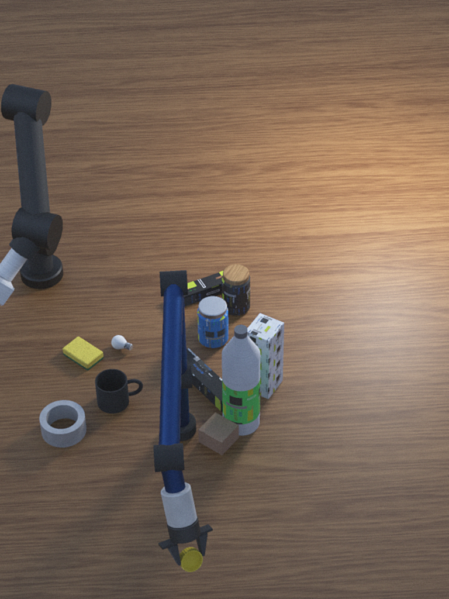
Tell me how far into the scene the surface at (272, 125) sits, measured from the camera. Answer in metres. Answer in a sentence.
The surface at (272, 125) sits about 4.15 meters away.
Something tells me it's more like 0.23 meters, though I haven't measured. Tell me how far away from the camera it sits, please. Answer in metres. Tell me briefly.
4.15 meters, roughly.
